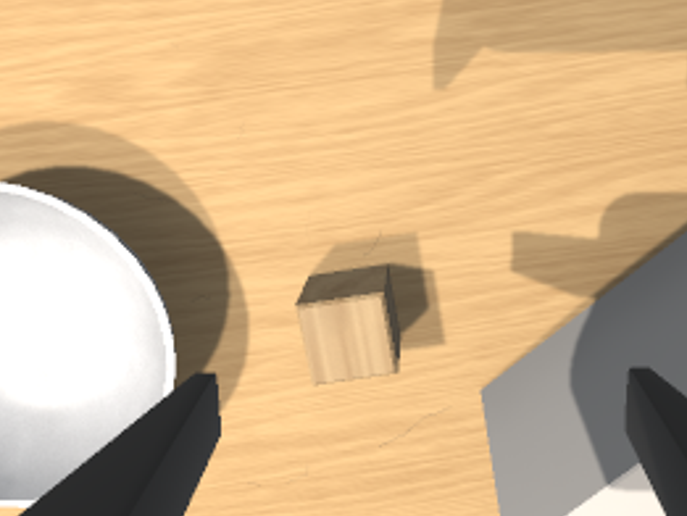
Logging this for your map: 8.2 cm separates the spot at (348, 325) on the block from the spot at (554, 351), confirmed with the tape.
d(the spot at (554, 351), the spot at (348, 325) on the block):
8.2 cm
